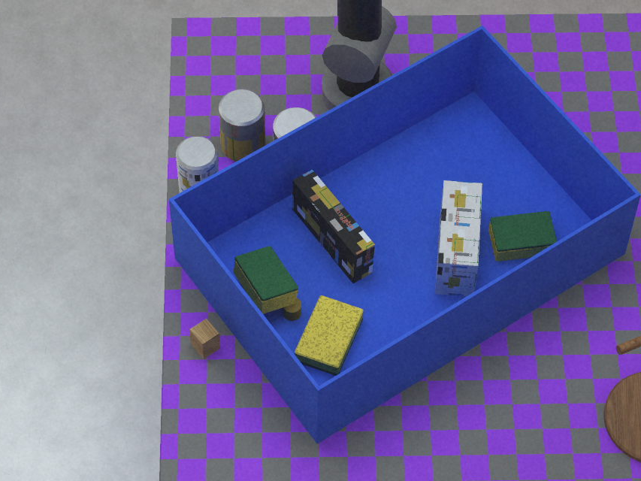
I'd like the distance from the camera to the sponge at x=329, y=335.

~2.99 meters

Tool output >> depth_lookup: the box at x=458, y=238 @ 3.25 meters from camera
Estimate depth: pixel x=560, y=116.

~3.3 meters

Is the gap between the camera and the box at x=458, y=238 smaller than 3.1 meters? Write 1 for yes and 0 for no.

0

